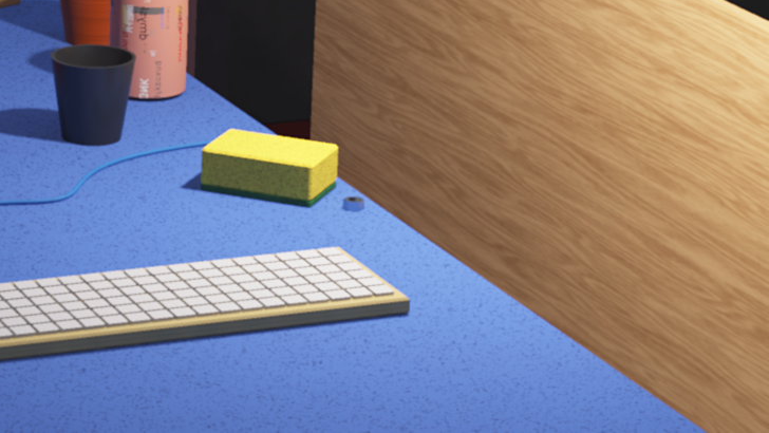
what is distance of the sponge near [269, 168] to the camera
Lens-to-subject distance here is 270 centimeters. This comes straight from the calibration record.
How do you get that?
Depth = 270.0 cm, as given
No estimate is needed, so the answer is 270.0 cm.
